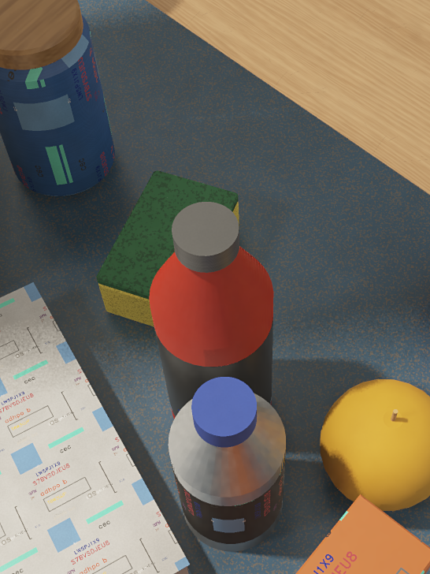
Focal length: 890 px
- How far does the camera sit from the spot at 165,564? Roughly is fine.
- Close to 47 cm.
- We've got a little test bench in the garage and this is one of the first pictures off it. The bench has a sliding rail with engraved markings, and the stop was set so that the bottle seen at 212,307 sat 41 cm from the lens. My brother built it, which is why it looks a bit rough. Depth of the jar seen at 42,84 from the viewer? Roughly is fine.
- 54 cm.
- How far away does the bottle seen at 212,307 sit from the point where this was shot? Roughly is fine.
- The camera is 41 cm from the bottle seen at 212,307.
